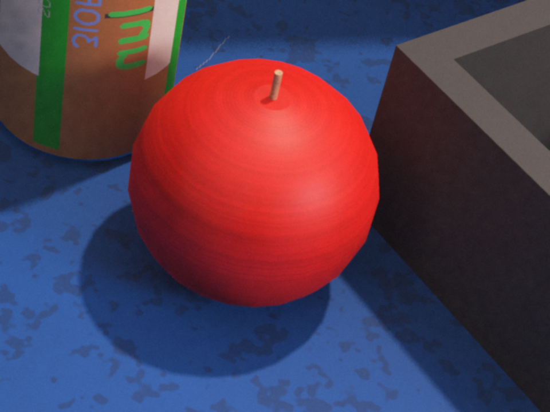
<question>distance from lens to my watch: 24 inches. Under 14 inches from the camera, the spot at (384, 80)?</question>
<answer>No</answer>
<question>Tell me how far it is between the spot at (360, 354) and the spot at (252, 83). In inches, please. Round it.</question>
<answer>4</answer>
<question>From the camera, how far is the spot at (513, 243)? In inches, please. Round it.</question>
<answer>17</answer>
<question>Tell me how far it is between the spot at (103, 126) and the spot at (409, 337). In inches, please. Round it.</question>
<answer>5</answer>
